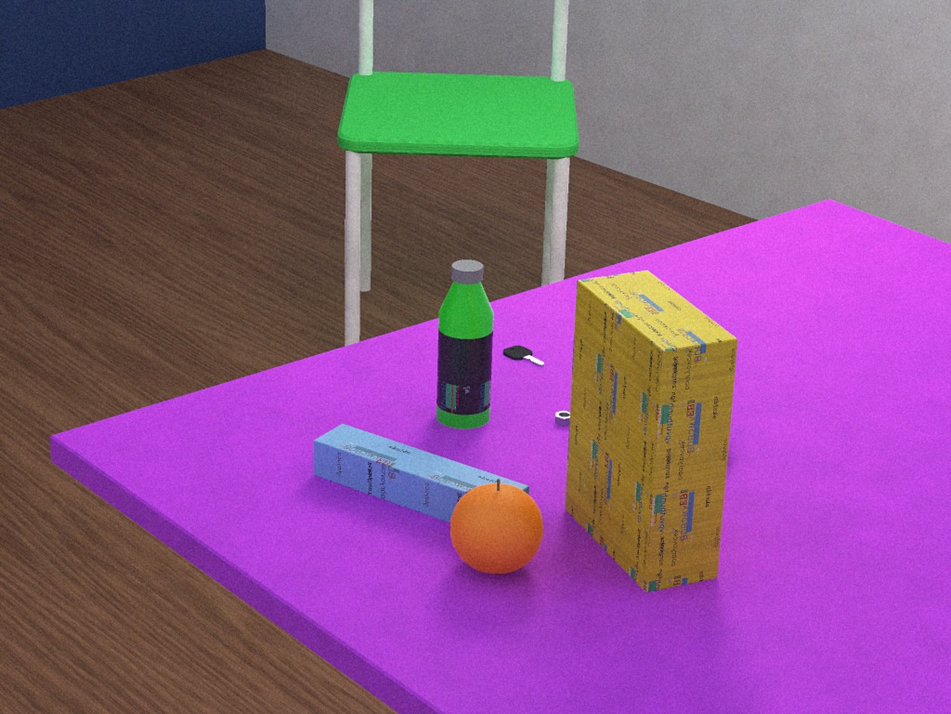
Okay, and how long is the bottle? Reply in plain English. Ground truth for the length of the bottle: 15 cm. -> That's given as 15 cm.
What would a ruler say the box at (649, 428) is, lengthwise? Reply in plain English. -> It's 24 cm long.
